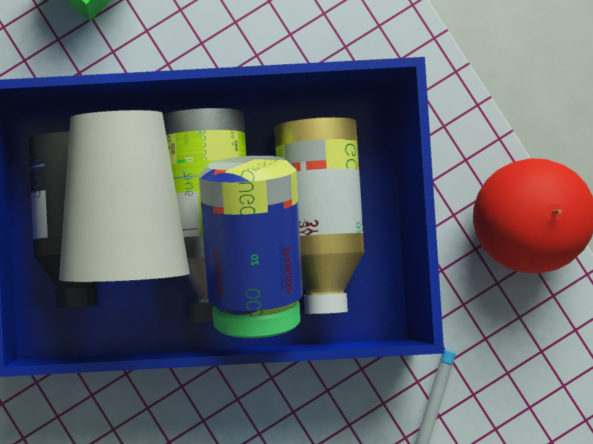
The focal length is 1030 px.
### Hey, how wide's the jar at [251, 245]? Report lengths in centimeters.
6.1

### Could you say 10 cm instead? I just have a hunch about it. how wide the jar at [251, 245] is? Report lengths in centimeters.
6.1

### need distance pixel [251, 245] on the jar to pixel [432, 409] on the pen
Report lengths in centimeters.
21.7

